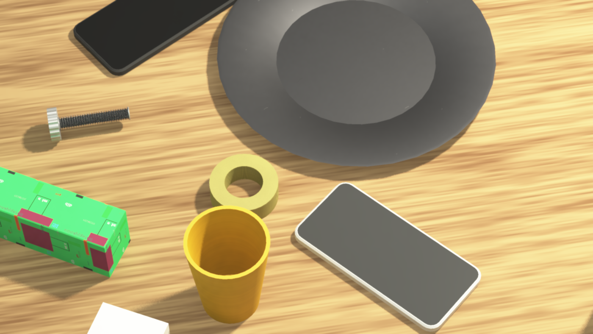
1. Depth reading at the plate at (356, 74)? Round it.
approximately 1.4m
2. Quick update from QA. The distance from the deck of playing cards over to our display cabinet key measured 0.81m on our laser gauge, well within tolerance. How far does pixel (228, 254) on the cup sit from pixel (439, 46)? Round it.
approximately 0.3m
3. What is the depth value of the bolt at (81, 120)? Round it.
approximately 1.3m
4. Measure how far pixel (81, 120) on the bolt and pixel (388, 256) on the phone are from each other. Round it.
approximately 0.3m
